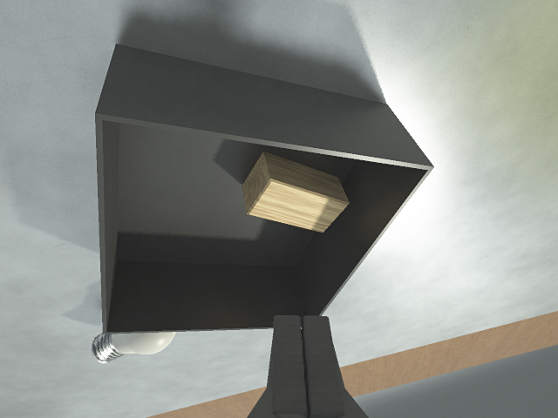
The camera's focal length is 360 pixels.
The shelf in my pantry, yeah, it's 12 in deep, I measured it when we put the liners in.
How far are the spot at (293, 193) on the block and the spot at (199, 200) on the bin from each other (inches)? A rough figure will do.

Roughly 3 in.

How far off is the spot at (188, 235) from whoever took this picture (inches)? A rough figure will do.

Roughly 10 in.

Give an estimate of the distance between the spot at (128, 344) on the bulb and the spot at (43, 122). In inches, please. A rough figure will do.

Roughly 7 in.

